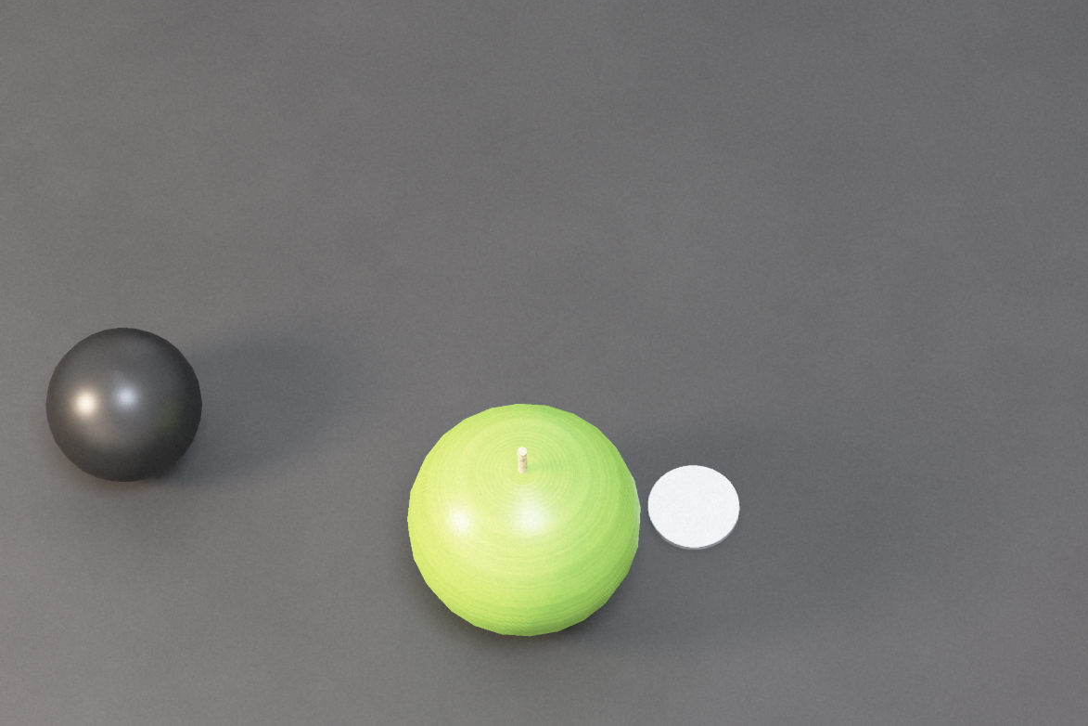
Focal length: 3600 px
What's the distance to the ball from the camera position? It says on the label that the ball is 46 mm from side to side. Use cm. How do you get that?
Real size: about 4.6 cm (as stated)
Opposite edges: (45, 404), (201, 404)
Size in pixels = 201 - 45 = 156 px
Depth = focal length * real size / size in pixels = 3600 * 4.6 / 156 = 106.2 cm
